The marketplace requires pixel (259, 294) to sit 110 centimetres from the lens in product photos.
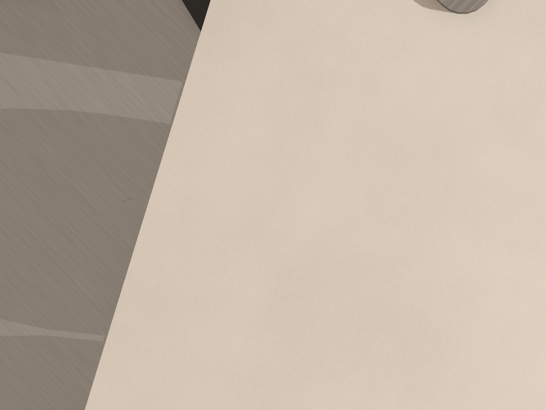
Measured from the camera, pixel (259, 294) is 77.1 centimetres away.
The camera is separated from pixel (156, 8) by 94.7 centimetres.
